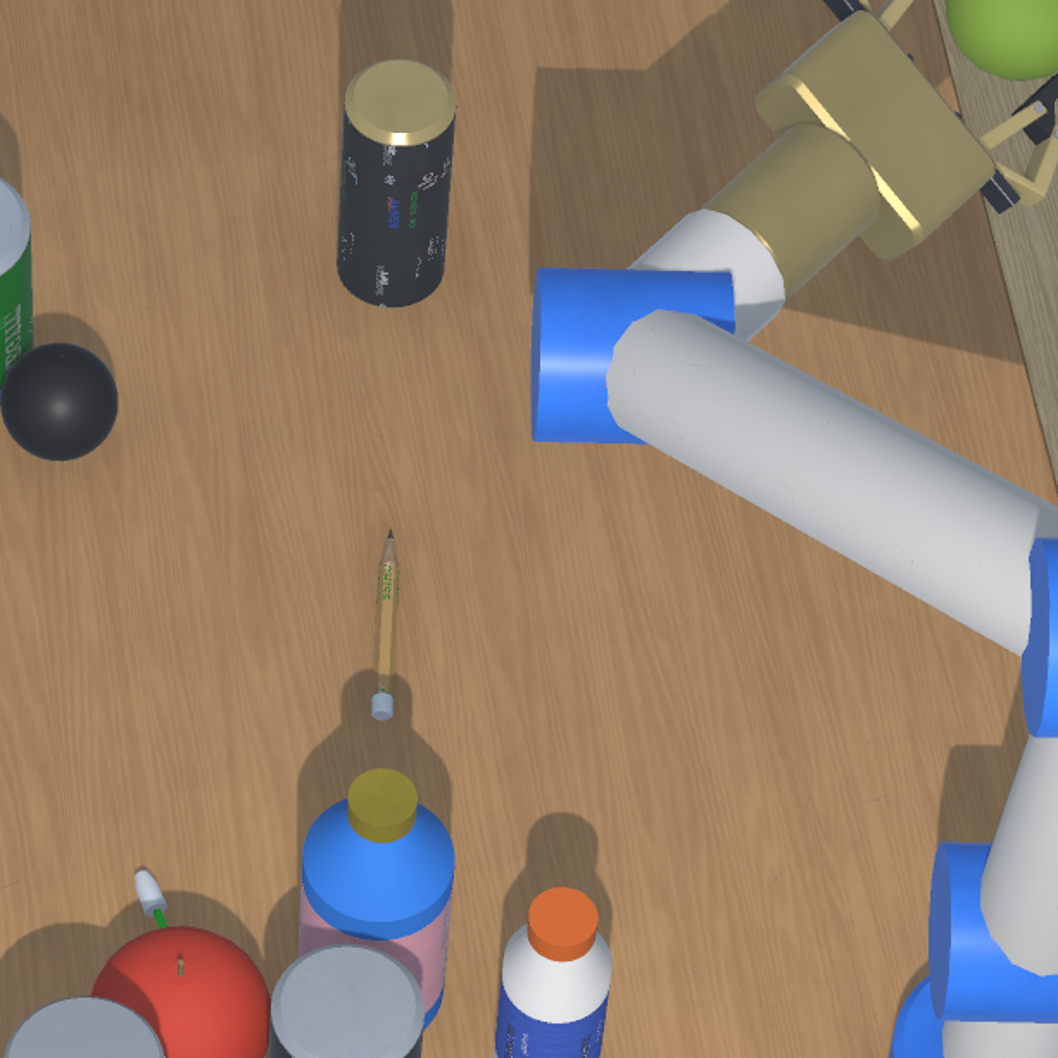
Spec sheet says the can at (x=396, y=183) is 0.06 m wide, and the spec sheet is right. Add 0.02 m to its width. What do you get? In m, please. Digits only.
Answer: 0.08
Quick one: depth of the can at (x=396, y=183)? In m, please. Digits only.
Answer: 3.15
